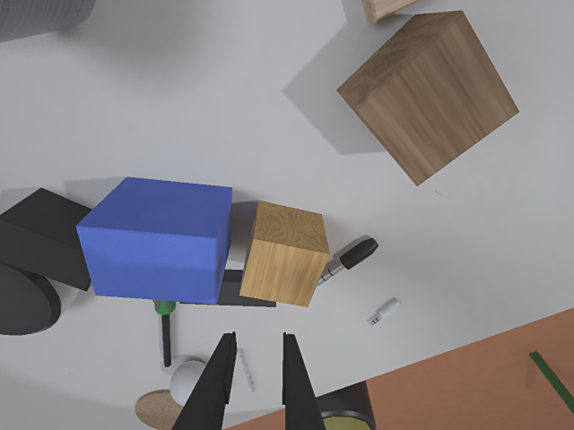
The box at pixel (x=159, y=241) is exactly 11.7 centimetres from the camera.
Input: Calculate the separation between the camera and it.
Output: The depth is 11.7 centimetres.
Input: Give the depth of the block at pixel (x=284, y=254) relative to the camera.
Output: The depth is 13.5 centimetres.
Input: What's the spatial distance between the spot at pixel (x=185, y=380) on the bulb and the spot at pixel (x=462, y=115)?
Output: 21.7 centimetres
